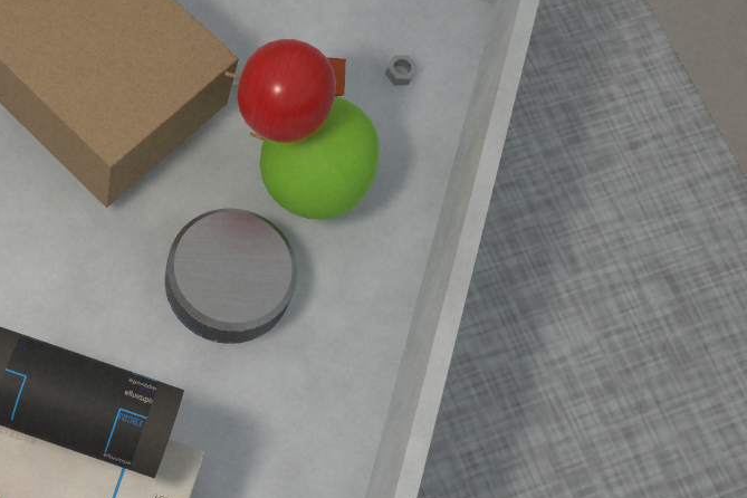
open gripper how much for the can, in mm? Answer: 84
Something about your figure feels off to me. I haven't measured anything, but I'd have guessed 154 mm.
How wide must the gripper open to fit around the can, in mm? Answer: 84
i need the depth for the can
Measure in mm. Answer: 896
